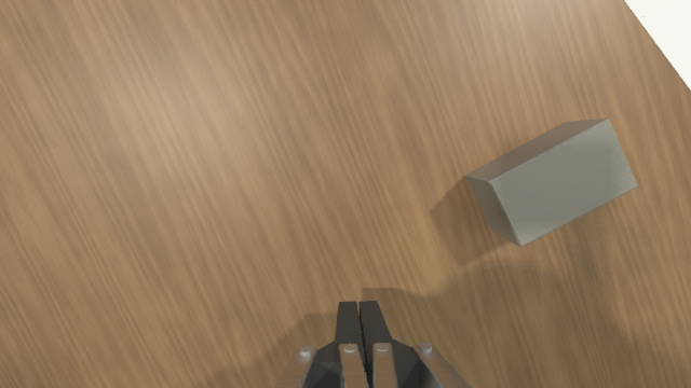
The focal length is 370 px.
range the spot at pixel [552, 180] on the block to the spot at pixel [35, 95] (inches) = 9.6
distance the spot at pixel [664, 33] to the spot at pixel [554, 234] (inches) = 4.3
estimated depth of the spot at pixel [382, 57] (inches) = 7
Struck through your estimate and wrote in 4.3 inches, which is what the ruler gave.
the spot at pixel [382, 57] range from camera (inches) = 4.3
